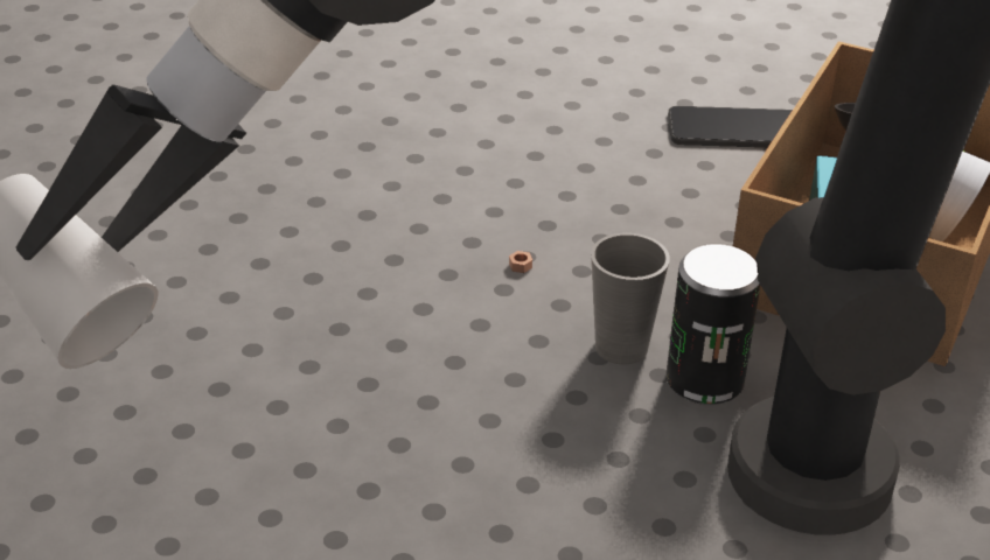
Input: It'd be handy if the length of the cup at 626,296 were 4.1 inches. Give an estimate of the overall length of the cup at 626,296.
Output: The longest visible dimension of the cup at 626,296 is 4.4 inches.
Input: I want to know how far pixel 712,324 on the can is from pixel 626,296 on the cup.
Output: Straight-line distance, pixel 712,324 on the can to pixel 626,296 on the cup: 3.1 inches.
